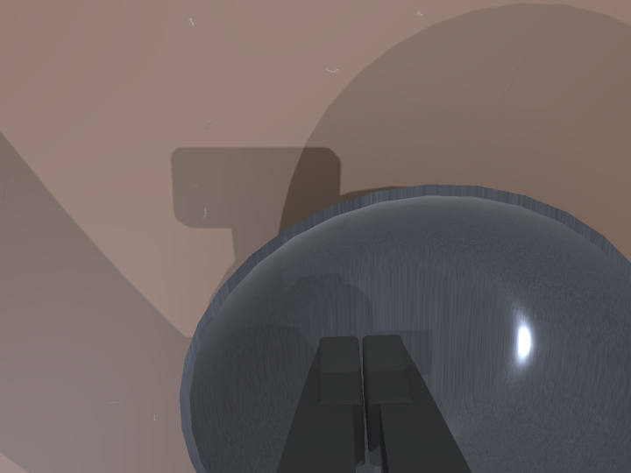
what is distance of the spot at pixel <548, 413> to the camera It's roughly 20.1 cm from the lens.
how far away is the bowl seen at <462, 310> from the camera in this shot That's 20.2 cm.
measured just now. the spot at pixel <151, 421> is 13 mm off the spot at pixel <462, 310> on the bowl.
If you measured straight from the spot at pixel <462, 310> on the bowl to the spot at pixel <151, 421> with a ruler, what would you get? That 13 mm doesn't fit this picture. I'd estimate 12.9 cm.
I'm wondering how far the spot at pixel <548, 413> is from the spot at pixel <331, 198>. roughly 11 cm
